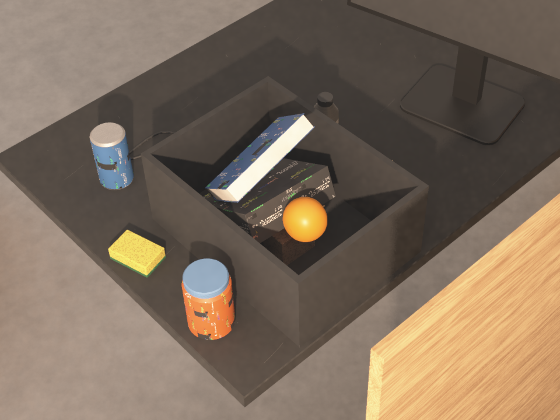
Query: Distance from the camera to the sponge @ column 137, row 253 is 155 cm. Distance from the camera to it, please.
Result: 155 cm
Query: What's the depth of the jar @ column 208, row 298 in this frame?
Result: About 139 cm
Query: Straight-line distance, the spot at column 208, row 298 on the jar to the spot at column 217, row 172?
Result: About 34.1 cm
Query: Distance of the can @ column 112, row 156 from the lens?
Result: About 161.9 cm
